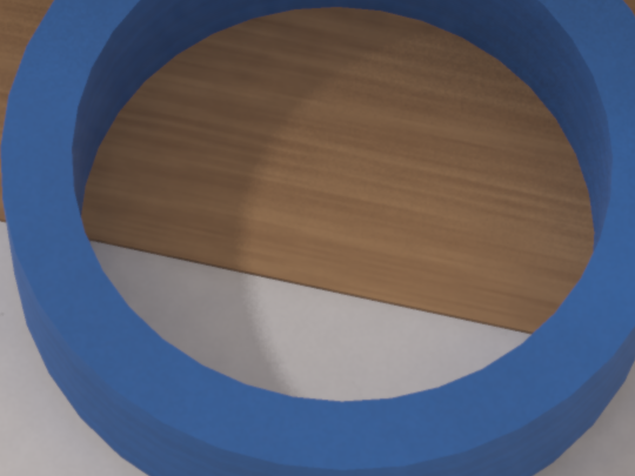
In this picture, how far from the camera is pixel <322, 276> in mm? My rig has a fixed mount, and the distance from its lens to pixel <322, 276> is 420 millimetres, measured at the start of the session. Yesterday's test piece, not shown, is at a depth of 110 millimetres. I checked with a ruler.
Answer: Depth: 420 millimetres.
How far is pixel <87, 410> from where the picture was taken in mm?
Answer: Depth: 404 millimetres.
